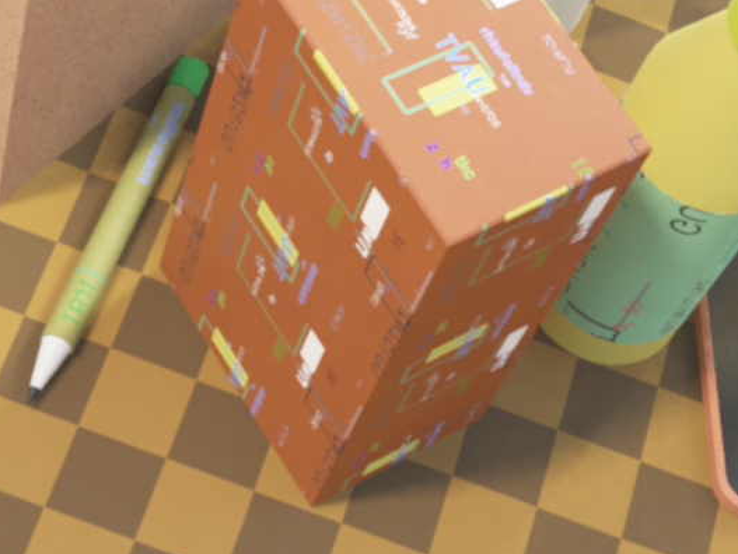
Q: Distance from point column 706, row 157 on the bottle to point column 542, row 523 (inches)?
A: approx 5.2 inches
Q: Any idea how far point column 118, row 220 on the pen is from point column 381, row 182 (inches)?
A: They're about 6.4 inches apart.
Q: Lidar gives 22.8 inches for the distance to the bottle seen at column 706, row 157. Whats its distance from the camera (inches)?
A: That's 22.8 inches.
